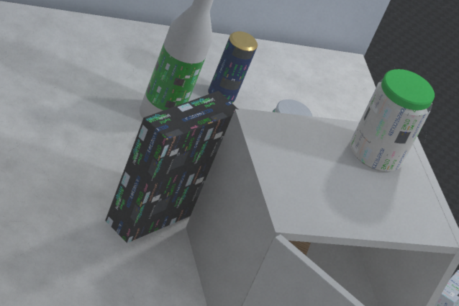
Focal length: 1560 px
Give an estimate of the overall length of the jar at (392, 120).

0.16 meters

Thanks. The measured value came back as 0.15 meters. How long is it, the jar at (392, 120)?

0.15 meters

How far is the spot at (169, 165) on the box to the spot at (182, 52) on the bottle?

0.28 meters

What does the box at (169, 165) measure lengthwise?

0.24 meters

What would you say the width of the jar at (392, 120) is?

0.08 meters

